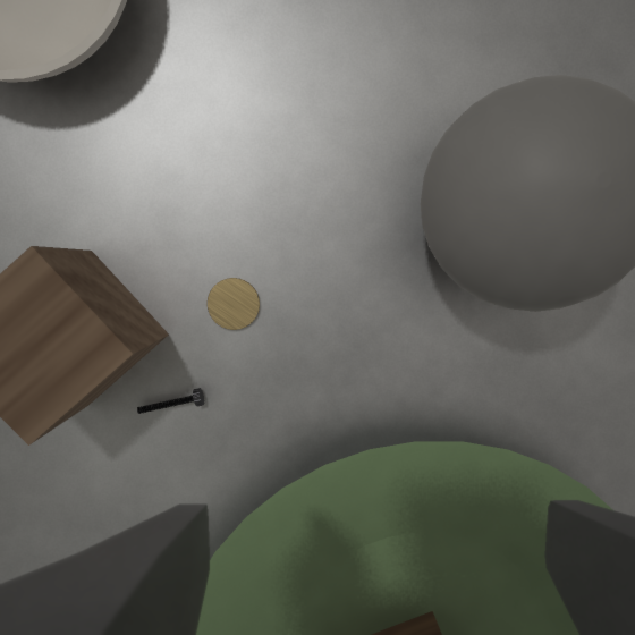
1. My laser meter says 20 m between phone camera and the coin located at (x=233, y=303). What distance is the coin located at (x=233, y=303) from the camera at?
That 20 m doesn't fit this picture. I'd estimate 19.8 cm.
